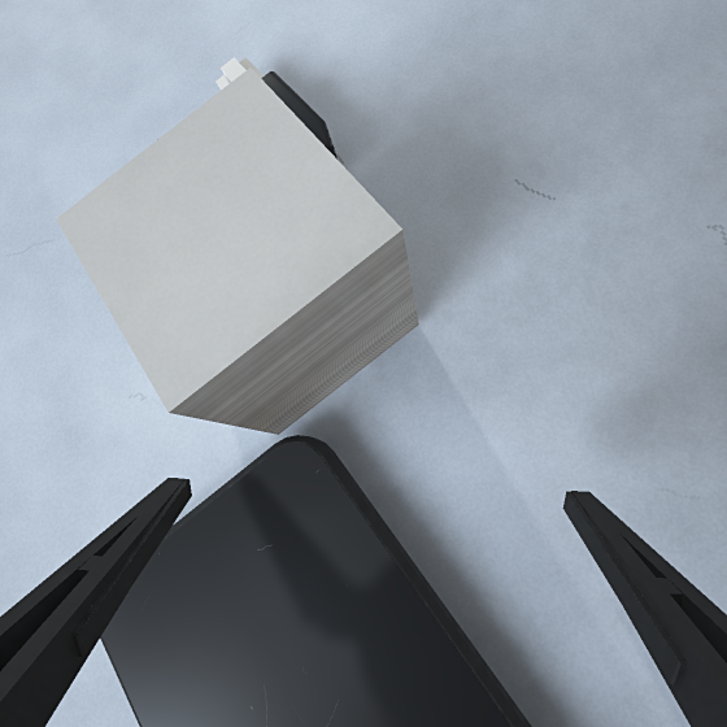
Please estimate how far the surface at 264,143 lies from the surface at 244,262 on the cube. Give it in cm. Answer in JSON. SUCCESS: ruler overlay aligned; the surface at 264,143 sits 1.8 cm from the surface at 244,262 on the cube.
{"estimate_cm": 1.8}

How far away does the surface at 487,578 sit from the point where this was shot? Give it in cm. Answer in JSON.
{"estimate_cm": 7.4}

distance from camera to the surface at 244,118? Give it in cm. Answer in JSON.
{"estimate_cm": 6}

